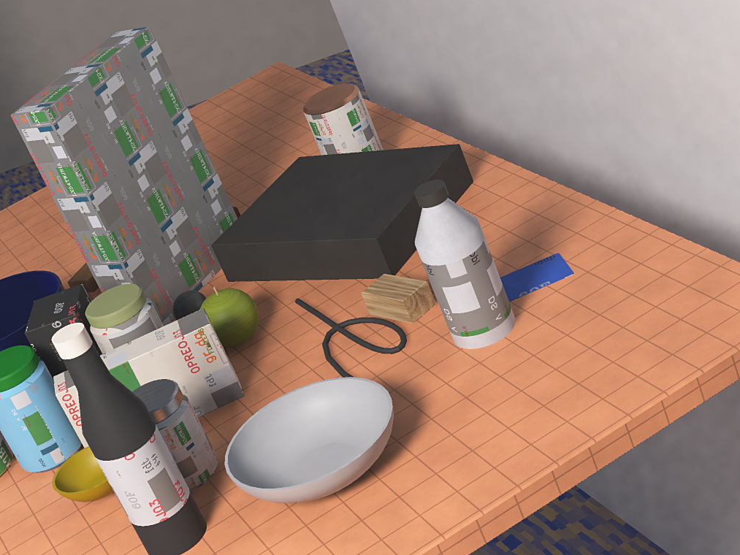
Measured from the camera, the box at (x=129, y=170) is 1.8 m away.
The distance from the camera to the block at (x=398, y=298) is 1.6 m.
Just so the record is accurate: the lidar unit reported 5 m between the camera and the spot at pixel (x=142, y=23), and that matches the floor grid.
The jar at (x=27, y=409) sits 1.6 m from the camera.
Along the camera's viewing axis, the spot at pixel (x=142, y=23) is 5 m out.
